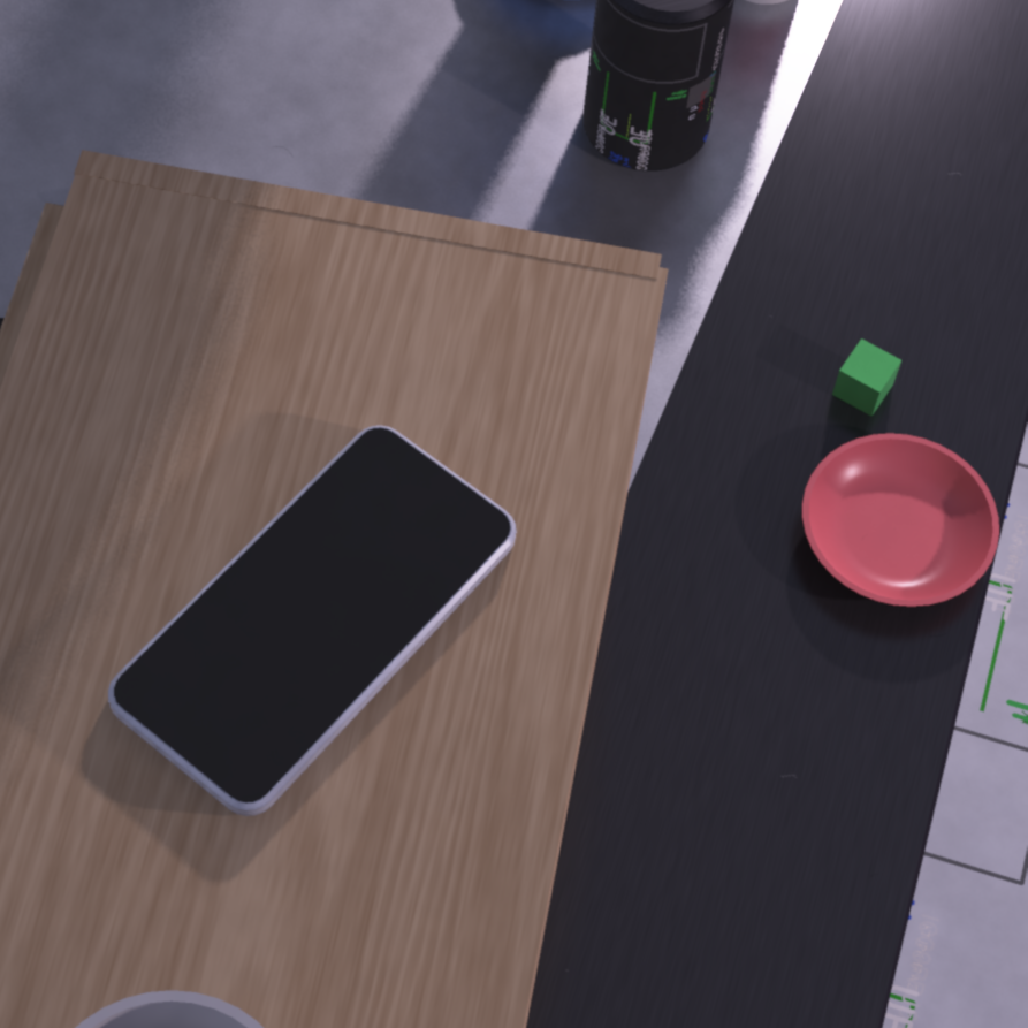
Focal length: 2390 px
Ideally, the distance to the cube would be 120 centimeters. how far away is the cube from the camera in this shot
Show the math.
True span ≈ 2.5 cm
Endpoints: (844, 365), (889, 389)
Span in the image = √((889 − 844)² + (389 − 365)²) = 51 px
Depth = focal length × true span ÷ span in the image = 2390 × 2.5 ÷ 51 = 117.2 cm
